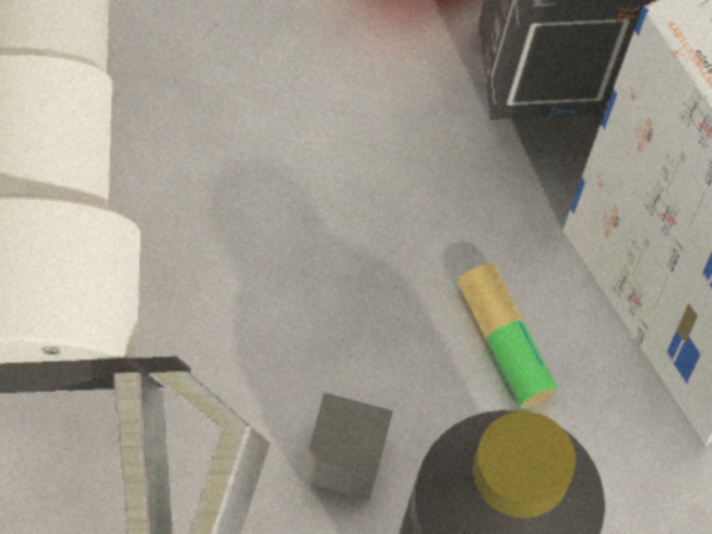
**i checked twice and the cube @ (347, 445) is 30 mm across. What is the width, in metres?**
0.03

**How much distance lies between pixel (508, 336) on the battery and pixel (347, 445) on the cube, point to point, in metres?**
0.09

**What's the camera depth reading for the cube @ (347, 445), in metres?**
1.72

